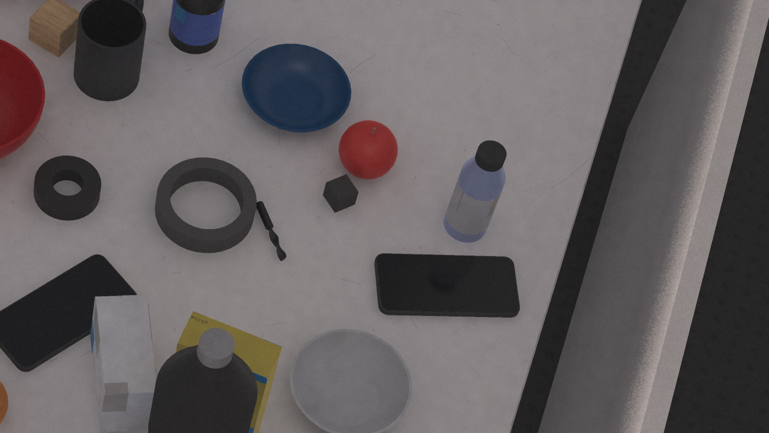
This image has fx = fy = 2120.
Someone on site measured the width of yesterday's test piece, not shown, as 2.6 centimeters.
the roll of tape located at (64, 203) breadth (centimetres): 7
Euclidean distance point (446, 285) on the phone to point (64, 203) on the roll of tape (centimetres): 40
